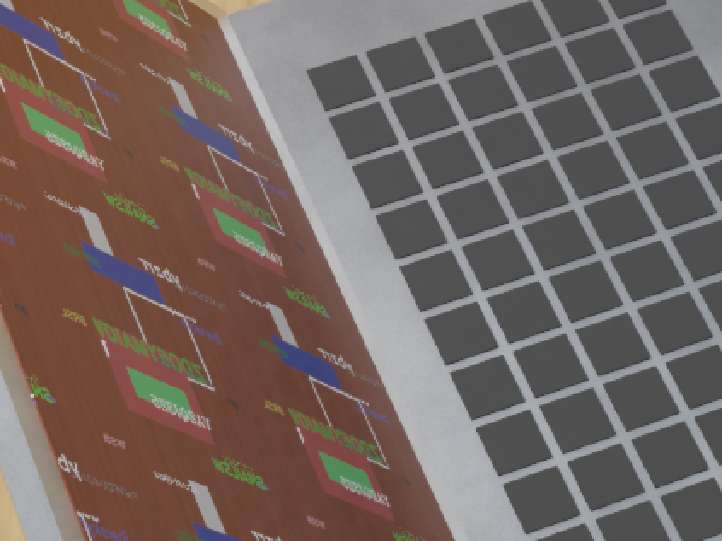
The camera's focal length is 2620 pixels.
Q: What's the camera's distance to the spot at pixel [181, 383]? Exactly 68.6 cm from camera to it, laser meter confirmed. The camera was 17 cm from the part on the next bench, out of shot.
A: 68.6 cm
